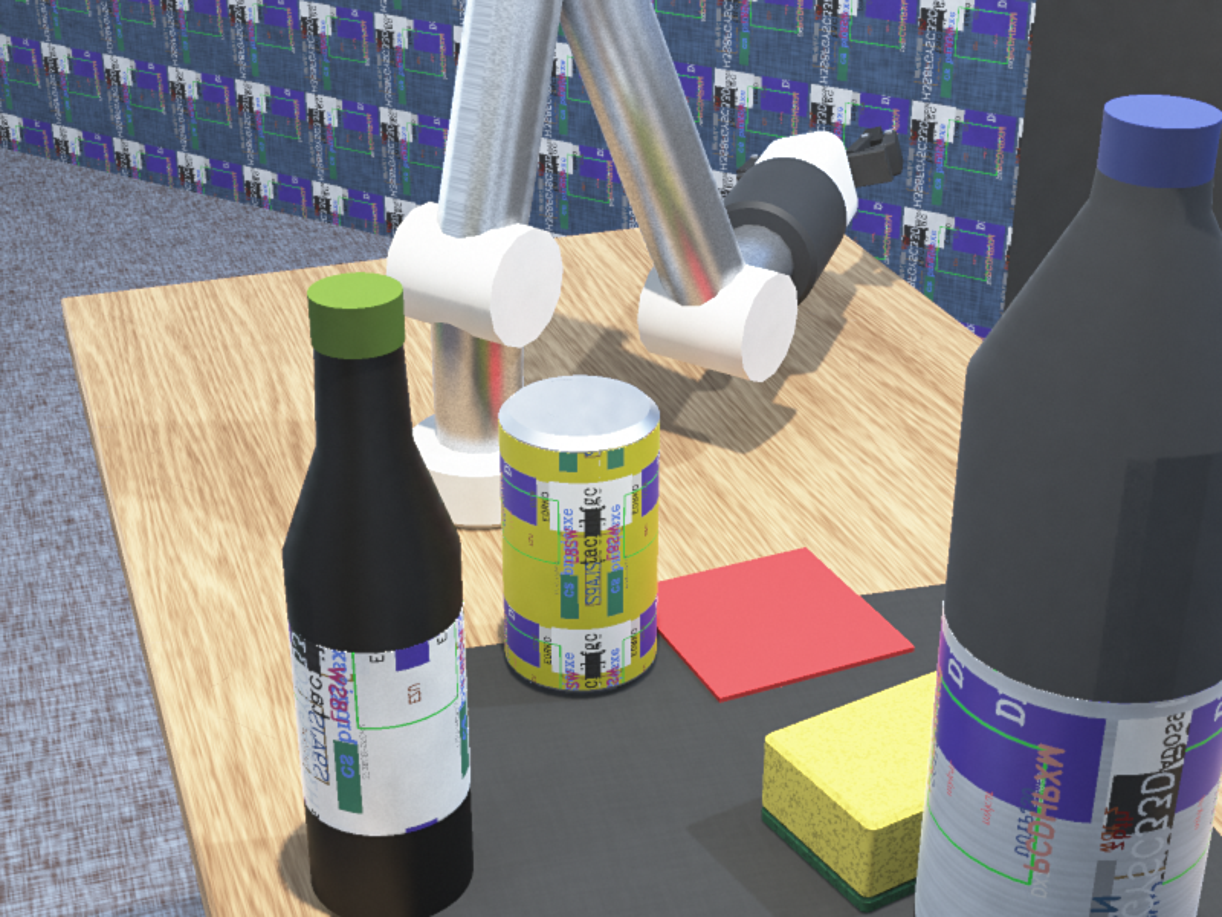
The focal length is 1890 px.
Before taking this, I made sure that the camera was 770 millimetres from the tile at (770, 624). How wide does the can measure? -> 58 millimetres
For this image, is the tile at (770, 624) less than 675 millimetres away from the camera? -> no
